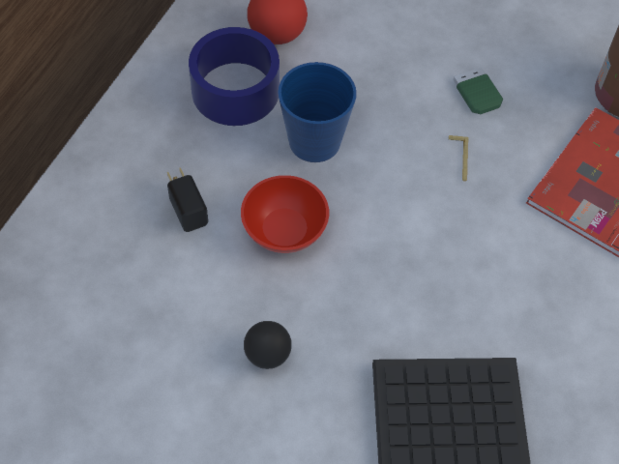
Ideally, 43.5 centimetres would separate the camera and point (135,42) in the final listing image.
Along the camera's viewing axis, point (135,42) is 152.4 centimetres out.
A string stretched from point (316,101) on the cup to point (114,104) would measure 21.4 centimetres.
